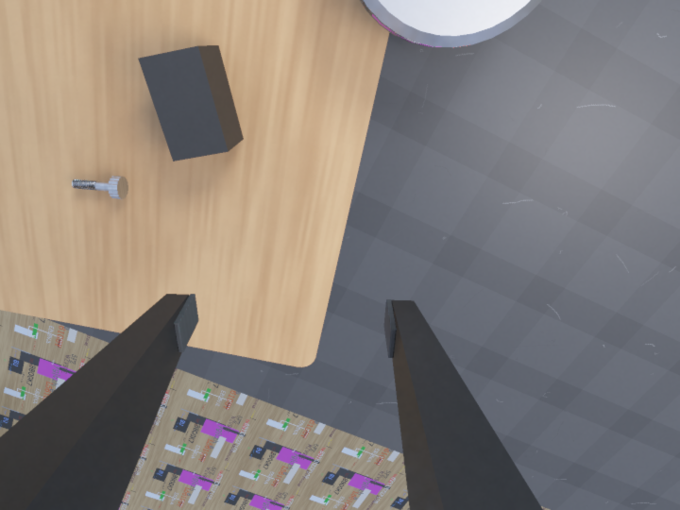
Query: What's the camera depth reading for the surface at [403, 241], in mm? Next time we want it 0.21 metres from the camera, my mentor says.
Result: Measured from the camera, the surface at [403, 241] is 243 mm away.
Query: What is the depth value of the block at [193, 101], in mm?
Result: The z-distance from the camera to the block at [193, 101] is 189 mm.
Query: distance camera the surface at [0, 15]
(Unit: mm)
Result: Measured from the camera, the surface at [0, 15] is 204 mm away.
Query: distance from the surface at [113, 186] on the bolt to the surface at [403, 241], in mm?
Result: A straight line from the surface at [113, 186] on the bolt to the surface at [403, 241] would be 152 mm long.
